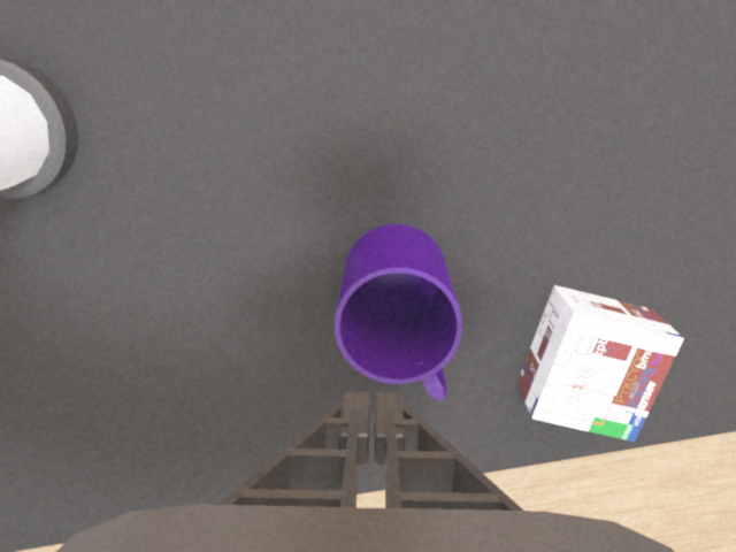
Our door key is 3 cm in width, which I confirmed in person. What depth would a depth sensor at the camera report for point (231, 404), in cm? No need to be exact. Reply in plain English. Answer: Point (231, 404) sits 47 cm from the camera.
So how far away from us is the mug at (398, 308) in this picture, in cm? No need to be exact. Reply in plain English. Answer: Relative to the camera, the mug at (398, 308) sits at a depth of 44 cm.
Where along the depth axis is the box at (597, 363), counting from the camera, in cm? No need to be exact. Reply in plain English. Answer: Relative to the camera, the box at (597, 363) sits at a depth of 40 cm.
